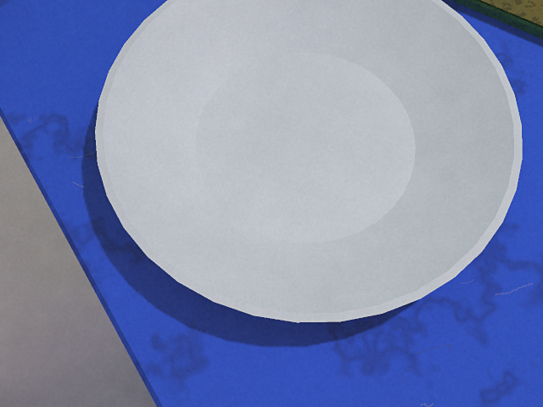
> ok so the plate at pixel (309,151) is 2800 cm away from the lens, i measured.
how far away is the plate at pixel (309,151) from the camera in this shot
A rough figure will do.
It looks closer to 24 cm, so I'd double-check that 2800 cm.
